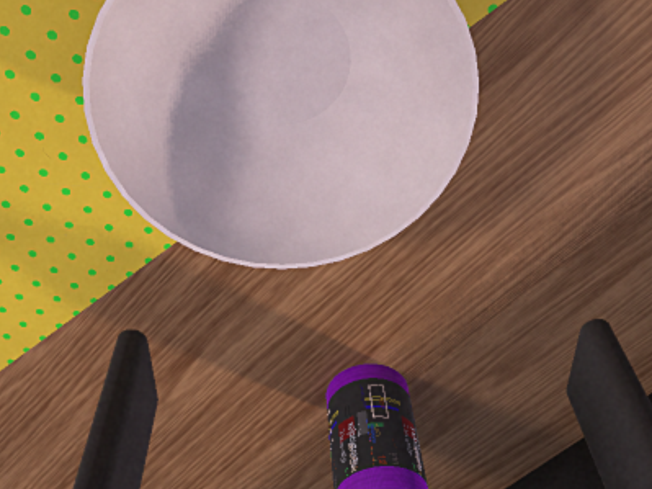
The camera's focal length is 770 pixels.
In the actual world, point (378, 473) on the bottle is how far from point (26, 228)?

28 cm

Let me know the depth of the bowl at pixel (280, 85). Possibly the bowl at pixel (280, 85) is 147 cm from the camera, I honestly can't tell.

44 cm

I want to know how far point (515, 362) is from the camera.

59 cm

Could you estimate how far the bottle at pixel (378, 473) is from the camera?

50 cm

